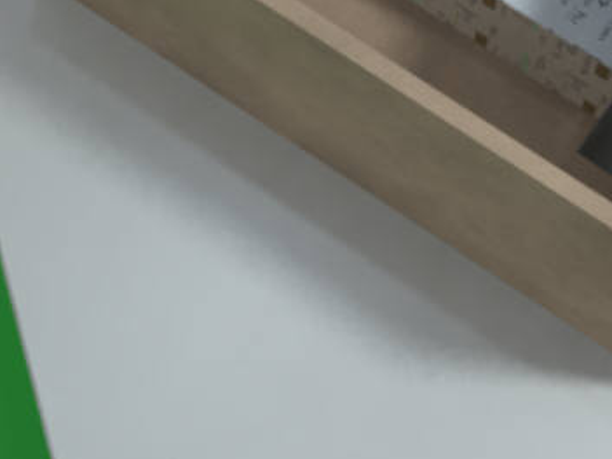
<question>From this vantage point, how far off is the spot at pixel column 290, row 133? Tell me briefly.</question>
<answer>1141 mm.</answer>
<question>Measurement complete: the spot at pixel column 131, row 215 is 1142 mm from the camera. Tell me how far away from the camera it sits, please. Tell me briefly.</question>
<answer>1142 mm.</answer>
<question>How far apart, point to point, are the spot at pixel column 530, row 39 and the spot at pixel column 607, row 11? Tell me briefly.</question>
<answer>44 mm</answer>
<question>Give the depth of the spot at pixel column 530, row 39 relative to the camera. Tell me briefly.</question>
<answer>Depth: 1117 mm.</answer>
